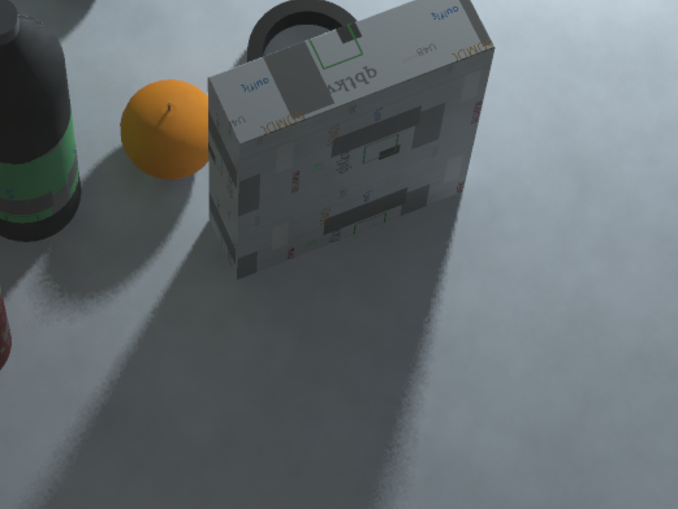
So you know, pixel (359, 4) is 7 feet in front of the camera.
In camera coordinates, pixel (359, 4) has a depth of 7 feet.
